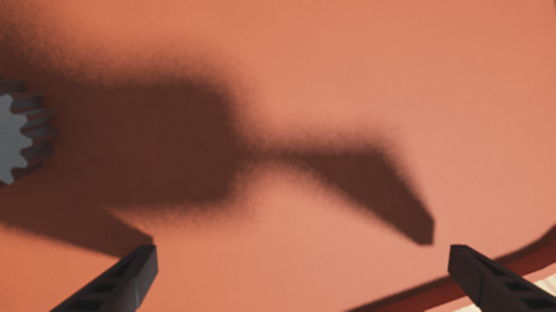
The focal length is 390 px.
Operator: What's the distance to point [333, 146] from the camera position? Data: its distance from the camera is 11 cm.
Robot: 11 cm
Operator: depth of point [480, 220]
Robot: 11.9 cm
